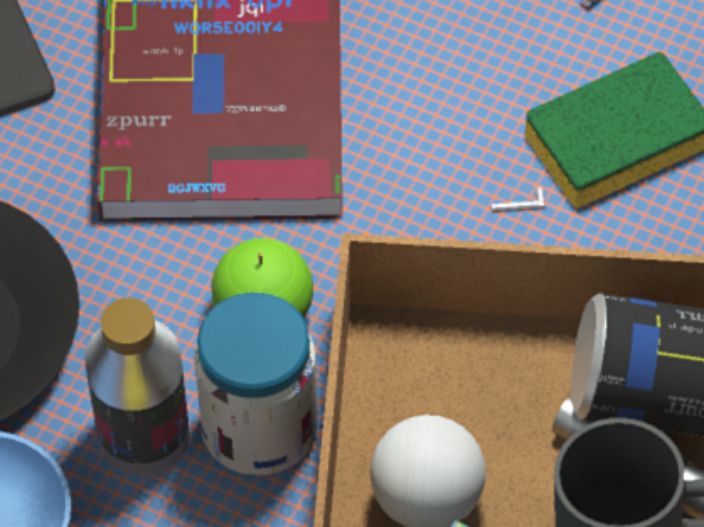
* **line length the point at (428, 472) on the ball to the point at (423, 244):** 0.15 m
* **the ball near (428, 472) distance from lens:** 1.65 m
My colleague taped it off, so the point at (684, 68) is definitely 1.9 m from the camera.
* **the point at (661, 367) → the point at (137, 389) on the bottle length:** 0.3 m
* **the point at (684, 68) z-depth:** 1.9 m
